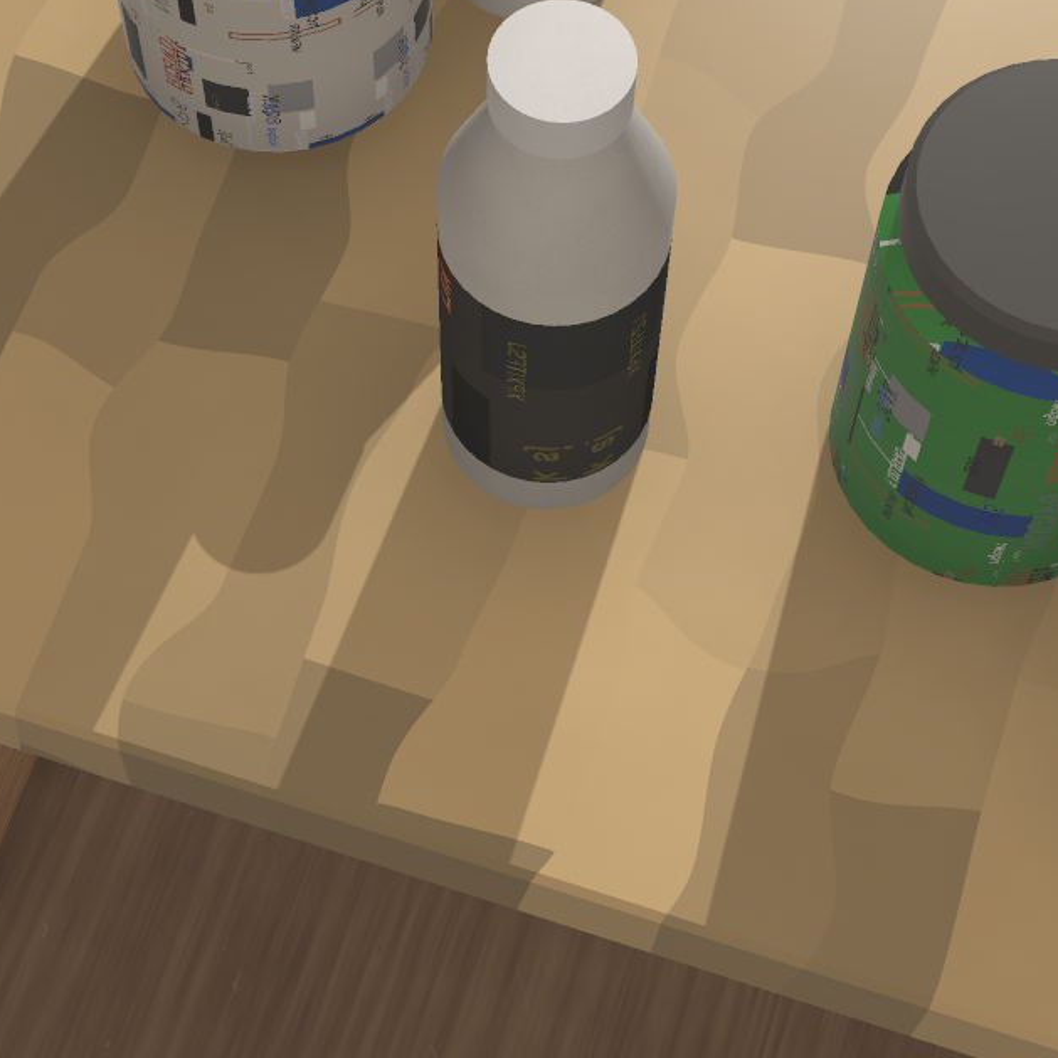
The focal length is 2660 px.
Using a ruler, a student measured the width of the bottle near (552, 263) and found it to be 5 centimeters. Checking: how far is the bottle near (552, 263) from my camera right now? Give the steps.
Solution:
Real size ≈ 5.0 cm (your figure)
Edge pixels: (438, 253), (668, 253)
Apparent size = 668 − 438 = 230 px
Depth = focal length × real size / apparent size = 2660 × 5.0 / 230 = 57.8 cm
